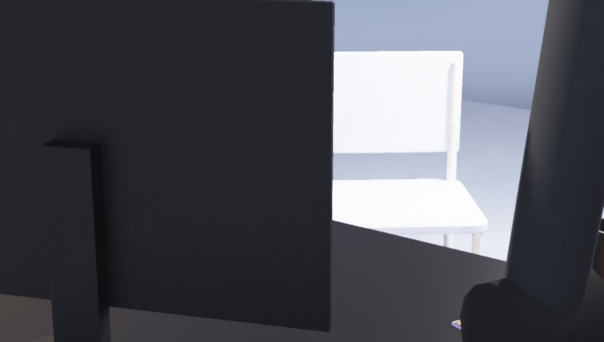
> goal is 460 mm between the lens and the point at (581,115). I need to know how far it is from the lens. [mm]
908 mm
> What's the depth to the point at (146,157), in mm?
1102 mm
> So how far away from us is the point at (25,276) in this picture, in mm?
1180 mm
